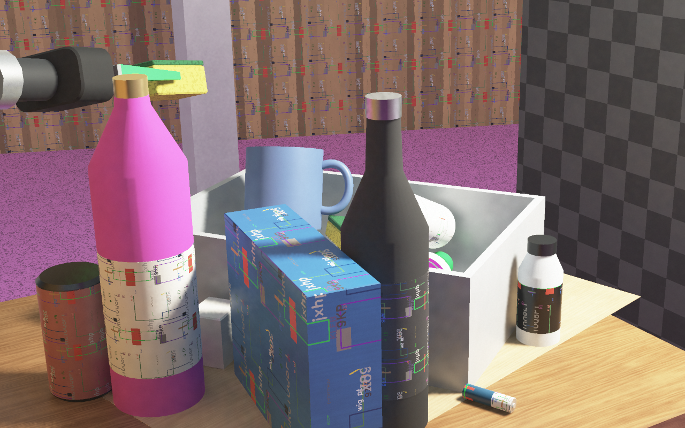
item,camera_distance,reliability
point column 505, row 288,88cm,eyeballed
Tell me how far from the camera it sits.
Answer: 103.1cm
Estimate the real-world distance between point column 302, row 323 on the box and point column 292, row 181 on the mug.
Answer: 37.8cm
